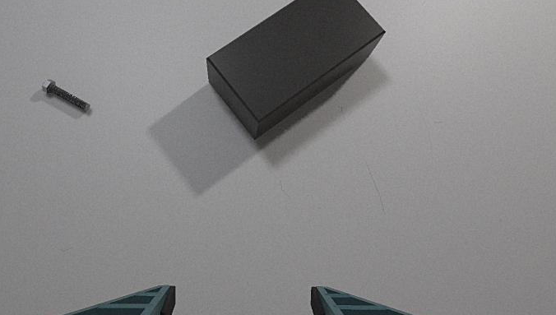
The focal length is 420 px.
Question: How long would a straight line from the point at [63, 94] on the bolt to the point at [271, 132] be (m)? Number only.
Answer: 0.13

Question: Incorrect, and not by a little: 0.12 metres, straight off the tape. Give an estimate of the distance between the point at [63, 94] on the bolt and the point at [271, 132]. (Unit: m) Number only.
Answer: 0.12

